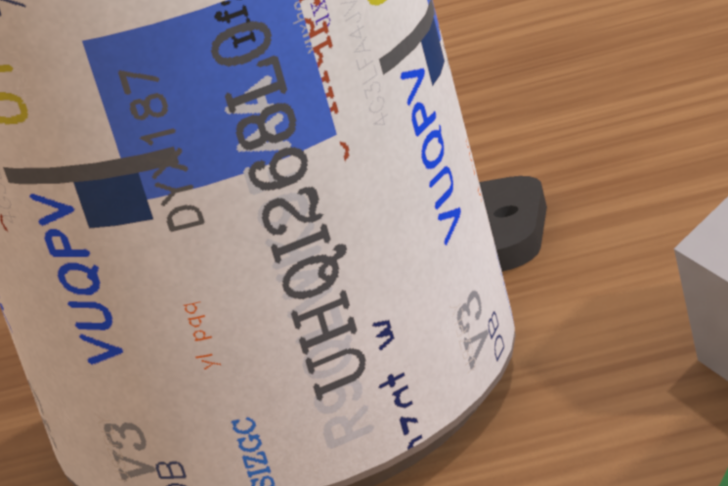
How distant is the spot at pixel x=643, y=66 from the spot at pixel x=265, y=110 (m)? Approximately 0.147 m.
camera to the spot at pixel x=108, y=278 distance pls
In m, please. It's 0.243 m away.
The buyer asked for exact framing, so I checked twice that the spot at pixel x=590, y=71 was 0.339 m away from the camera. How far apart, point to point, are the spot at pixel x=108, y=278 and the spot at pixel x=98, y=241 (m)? 0.005 m
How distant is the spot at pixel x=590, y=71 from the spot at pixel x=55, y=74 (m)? I get 0.146 m.
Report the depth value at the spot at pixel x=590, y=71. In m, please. You said it's 0.339 m.
